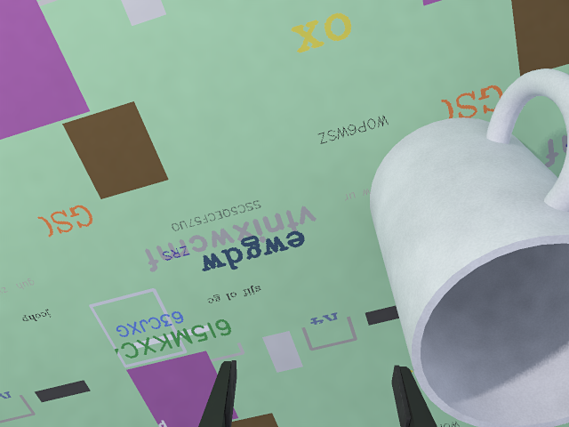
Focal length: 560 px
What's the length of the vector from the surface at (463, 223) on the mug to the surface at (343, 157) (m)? 0.098
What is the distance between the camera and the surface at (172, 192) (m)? 0.285
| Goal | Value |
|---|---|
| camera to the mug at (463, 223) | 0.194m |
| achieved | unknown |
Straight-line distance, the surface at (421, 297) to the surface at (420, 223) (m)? 0.035
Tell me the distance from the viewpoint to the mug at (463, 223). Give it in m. 0.188
